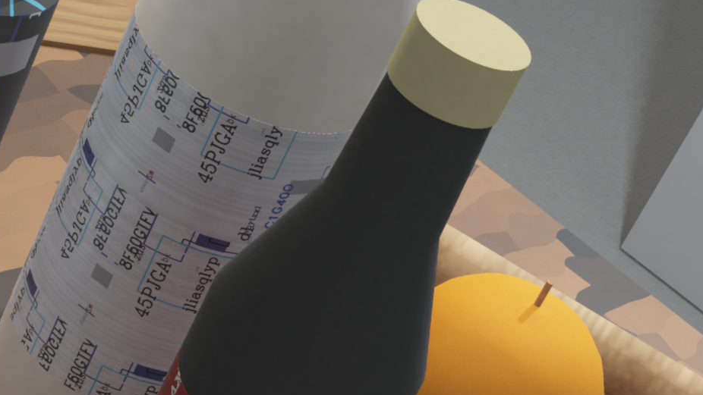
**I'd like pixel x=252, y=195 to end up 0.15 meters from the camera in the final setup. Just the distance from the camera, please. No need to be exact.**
0.65 meters.

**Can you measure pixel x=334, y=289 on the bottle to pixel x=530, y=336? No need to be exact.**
0.22 meters.

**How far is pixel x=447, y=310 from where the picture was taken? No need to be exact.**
0.78 meters.

